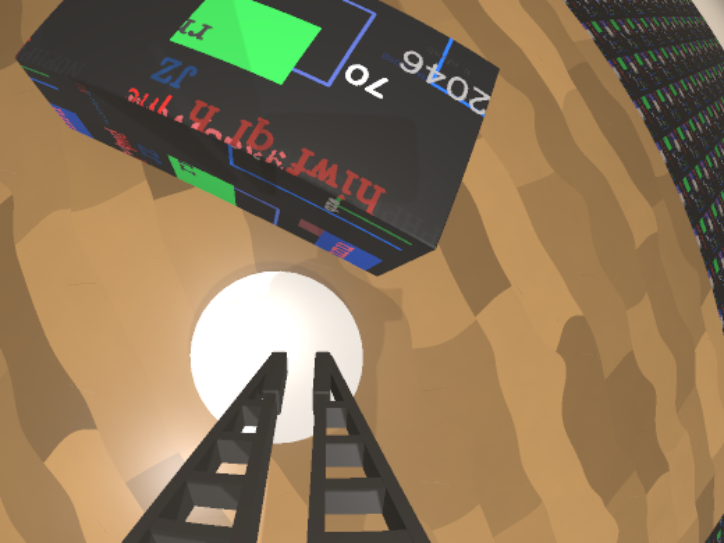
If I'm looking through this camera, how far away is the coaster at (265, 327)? 0.222 meters
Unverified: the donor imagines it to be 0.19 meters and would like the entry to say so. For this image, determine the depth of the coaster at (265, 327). 0.222 meters
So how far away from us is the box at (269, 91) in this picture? 0.159 meters
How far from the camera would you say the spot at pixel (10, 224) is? 0.19 meters
